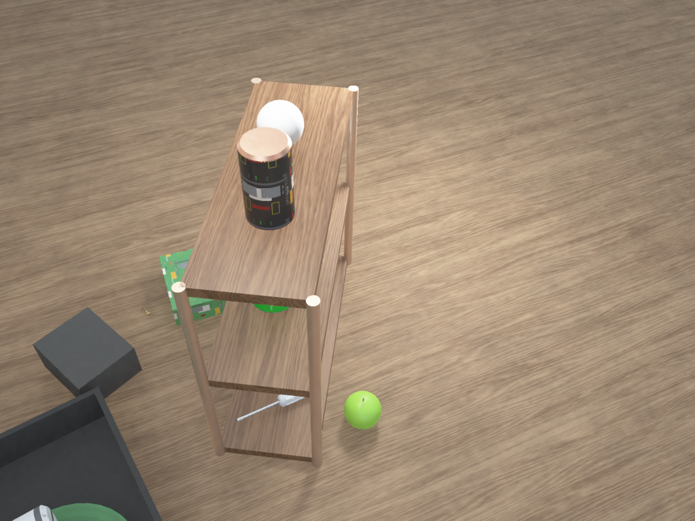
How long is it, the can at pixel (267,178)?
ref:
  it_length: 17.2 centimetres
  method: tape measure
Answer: 17.2 centimetres
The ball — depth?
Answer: 122.2 centimetres
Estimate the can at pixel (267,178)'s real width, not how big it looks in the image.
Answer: 8.4 centimetres
